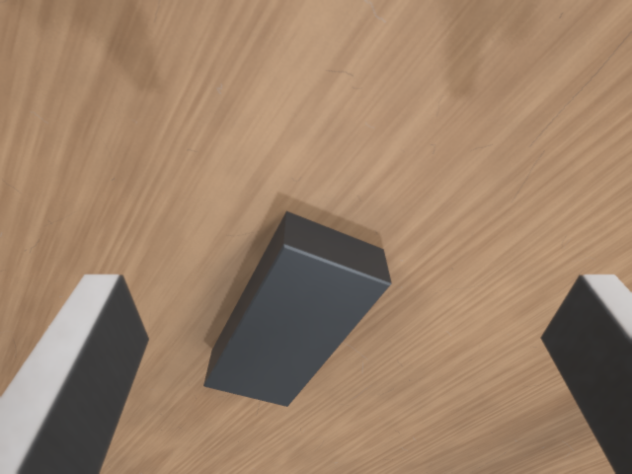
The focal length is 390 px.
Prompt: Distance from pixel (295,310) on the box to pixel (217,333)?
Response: 6.8 cm

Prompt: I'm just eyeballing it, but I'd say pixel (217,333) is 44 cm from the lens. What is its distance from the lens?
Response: 21.6 cm

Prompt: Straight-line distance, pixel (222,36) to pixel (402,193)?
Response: 8.8 cm

